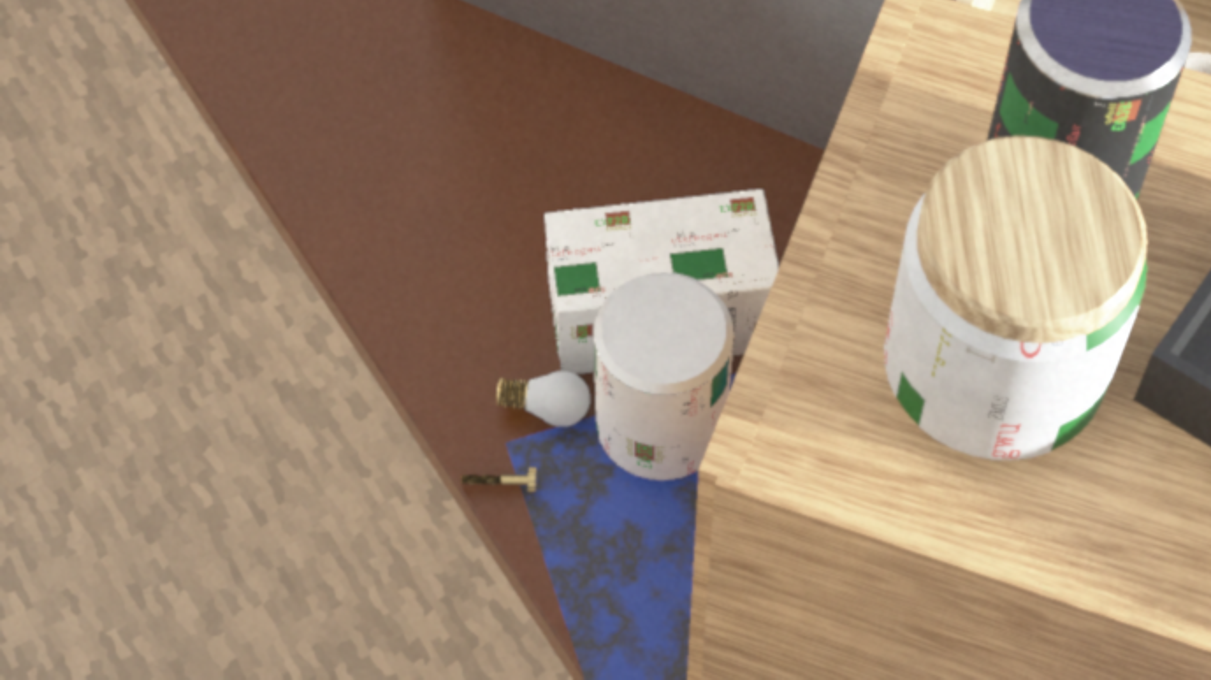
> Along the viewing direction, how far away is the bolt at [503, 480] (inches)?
47 inches.
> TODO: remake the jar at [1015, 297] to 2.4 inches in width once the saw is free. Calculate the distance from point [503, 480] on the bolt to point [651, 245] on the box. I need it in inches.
~6.1 inches
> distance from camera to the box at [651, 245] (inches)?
It's 47.6 inches away.
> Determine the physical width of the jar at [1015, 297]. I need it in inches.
Around 3.4 inches across.
